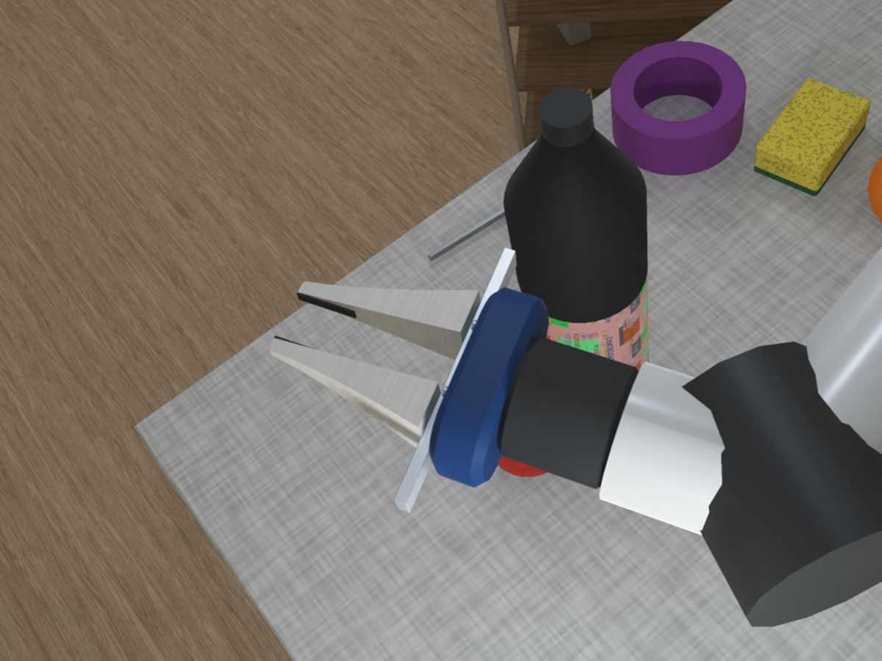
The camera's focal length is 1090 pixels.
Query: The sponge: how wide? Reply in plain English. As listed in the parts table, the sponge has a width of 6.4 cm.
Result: For the sponge, the width is 6.4 cm.
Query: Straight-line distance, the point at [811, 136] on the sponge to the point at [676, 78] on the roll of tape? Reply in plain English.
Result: From the point at [811, 136] on the sponge to the point at [676, 78] on the roll of tape it is 14 cm.
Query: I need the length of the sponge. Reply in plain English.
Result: Along its longest axis, the sponge measures 9.6 cm.
